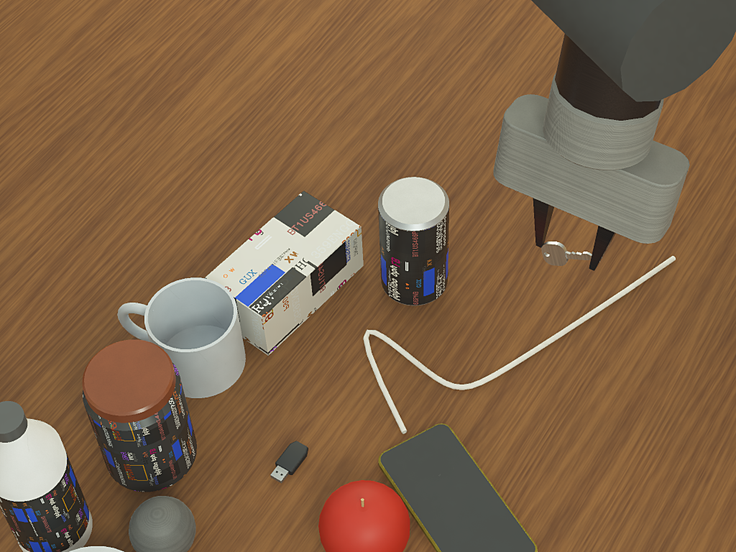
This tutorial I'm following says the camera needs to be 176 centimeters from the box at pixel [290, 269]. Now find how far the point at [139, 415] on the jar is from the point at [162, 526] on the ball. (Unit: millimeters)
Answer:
97
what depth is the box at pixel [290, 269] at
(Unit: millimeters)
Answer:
1288
